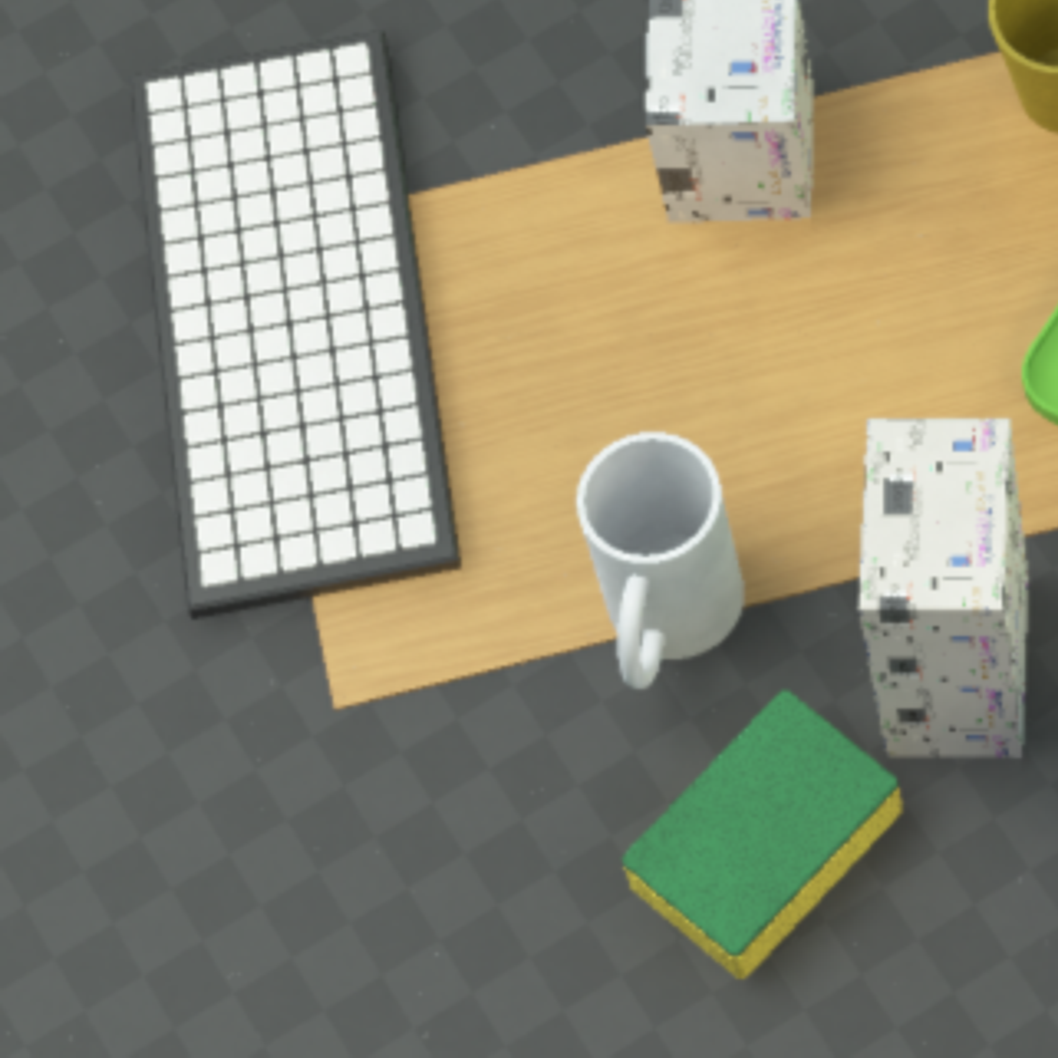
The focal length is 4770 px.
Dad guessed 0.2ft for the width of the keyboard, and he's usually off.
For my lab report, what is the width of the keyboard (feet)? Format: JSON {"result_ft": 0.4}
